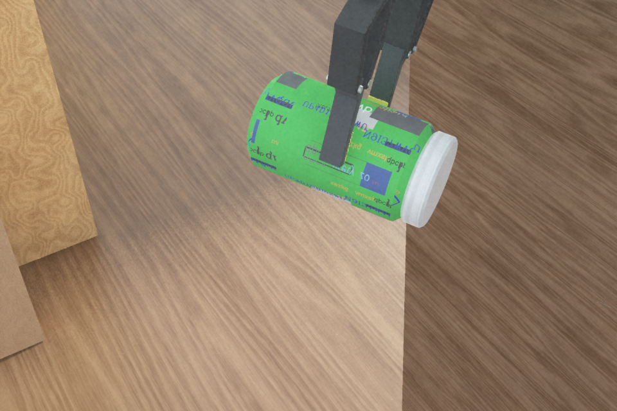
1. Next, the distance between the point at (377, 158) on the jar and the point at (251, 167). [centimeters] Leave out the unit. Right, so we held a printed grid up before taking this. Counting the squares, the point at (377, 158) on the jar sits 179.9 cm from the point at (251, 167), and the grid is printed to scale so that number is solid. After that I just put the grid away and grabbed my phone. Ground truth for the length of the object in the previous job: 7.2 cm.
179.9
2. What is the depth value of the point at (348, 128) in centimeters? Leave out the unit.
61.1
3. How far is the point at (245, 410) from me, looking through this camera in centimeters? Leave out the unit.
178
